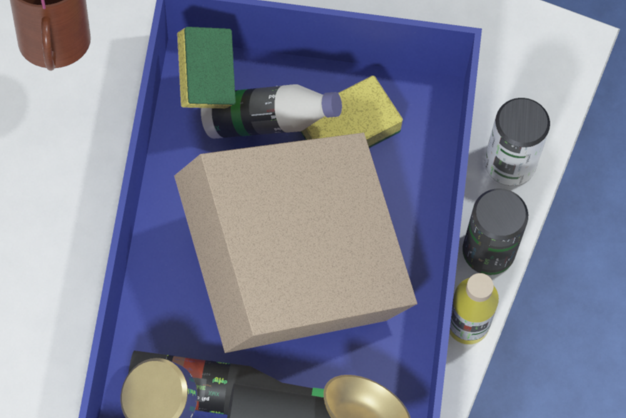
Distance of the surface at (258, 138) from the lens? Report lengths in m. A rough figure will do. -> 2.3 meters
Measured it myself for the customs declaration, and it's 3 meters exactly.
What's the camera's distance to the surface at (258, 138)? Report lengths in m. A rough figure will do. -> 3 meters
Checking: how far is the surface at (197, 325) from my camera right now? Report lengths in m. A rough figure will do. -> 2.9 meters
